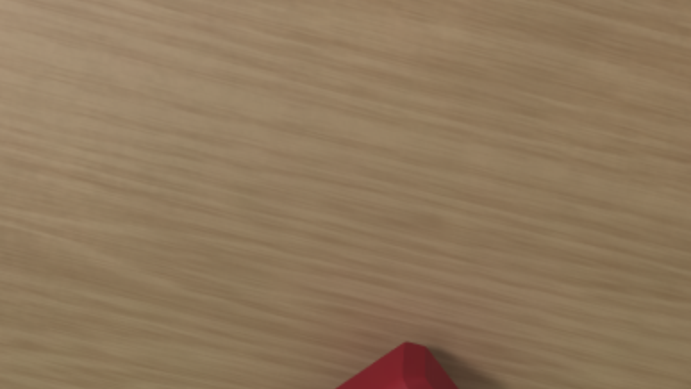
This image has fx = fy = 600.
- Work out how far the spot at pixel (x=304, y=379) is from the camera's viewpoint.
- 12.8 centimeters.
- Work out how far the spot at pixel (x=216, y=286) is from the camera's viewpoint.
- 12.7 centimeters.
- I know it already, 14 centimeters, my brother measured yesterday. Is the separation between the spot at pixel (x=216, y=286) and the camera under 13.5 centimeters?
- No.
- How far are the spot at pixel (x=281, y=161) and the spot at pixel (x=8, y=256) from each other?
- 6.7 centimeters.
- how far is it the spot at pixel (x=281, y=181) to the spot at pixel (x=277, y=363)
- 4.3 centimeters.
